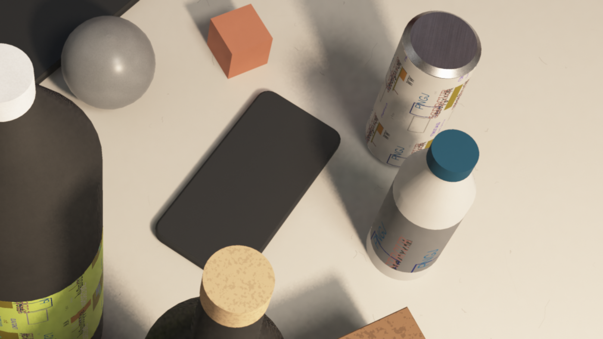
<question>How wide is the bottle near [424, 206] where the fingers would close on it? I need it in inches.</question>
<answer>2 inches</answer>
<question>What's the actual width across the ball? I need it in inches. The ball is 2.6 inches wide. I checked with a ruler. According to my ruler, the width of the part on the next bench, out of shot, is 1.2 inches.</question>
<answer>2.6 inches</answer>
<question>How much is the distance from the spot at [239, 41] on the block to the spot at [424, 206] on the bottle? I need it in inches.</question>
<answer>8.5 inches</answer>
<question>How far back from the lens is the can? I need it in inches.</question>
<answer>30.4 inches</answer>
